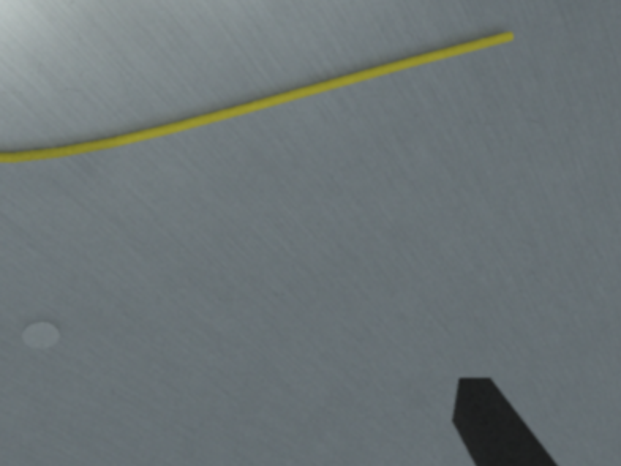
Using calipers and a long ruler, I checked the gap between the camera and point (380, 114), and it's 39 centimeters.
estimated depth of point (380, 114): 39 centimeters.
